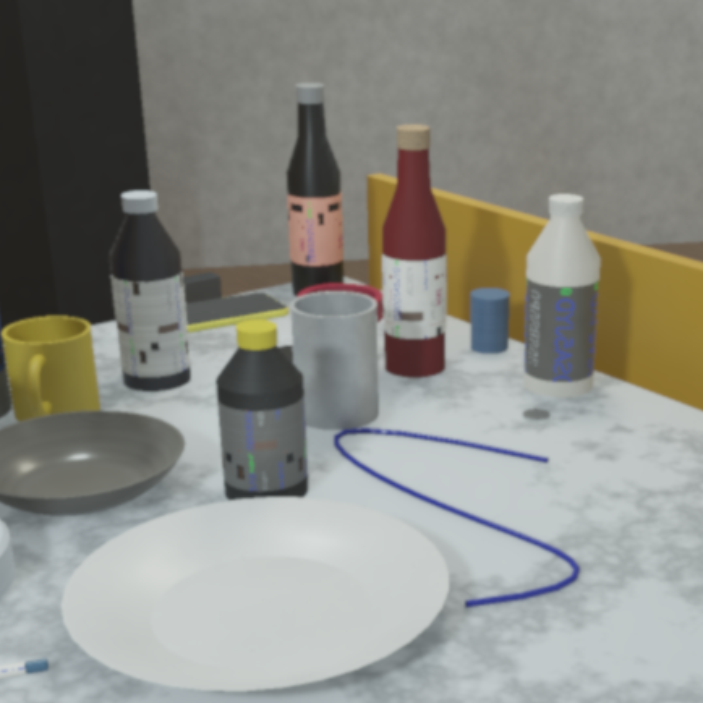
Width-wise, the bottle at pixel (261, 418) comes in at 6.2 cm.
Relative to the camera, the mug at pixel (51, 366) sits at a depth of 107.6 cm.
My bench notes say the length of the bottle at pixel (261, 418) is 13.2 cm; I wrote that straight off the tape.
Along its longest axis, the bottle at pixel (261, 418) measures 13.2 cm.
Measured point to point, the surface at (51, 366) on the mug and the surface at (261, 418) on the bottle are 25.4 cm apart.
